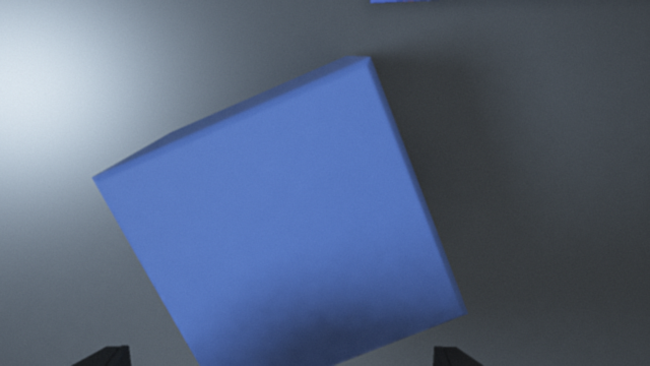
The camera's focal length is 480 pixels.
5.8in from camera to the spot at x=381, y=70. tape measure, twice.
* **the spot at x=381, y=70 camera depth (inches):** 5.8
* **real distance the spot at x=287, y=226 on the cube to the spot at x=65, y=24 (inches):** 3.9
